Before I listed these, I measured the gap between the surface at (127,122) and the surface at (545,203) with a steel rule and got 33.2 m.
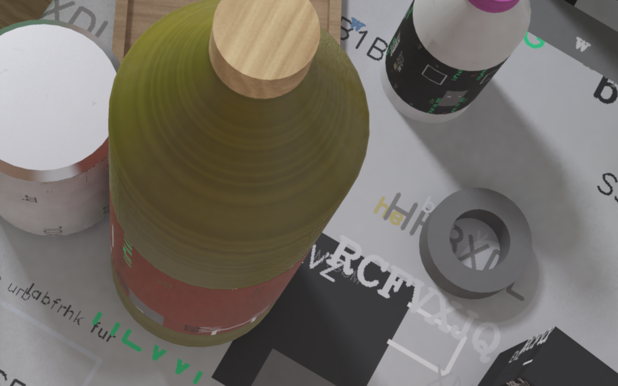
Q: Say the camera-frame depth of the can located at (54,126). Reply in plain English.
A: Roughly 54.7 cm from the viewpoint.
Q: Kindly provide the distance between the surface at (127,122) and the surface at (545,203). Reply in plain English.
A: About 33.2 cm, going by the photo. Is 33.2 m a typo?
